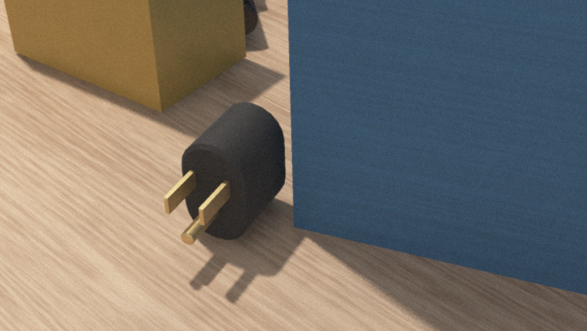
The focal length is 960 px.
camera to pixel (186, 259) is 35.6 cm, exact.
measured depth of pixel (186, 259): 35.6 cm
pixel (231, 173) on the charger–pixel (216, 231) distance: 3.1 cm
